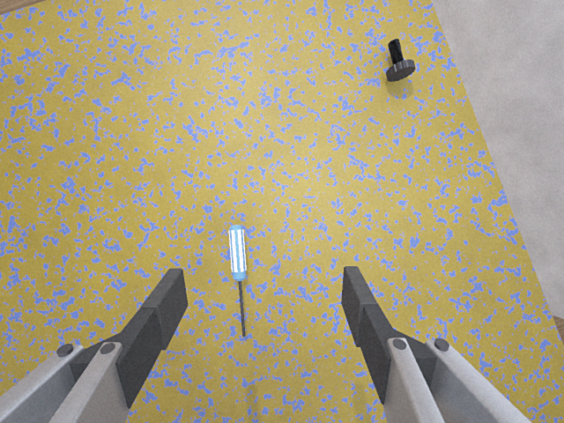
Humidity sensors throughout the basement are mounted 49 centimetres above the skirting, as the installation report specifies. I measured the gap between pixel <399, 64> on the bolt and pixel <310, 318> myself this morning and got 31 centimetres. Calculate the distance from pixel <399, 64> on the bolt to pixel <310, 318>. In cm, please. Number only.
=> 31
